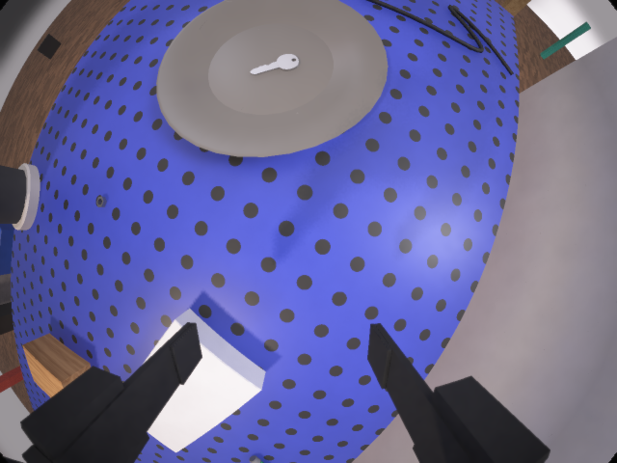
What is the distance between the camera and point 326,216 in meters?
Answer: 0.17 m
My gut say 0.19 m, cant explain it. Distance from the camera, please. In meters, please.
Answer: 0.17 m
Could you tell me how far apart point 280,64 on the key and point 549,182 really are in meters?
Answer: 0.438 m
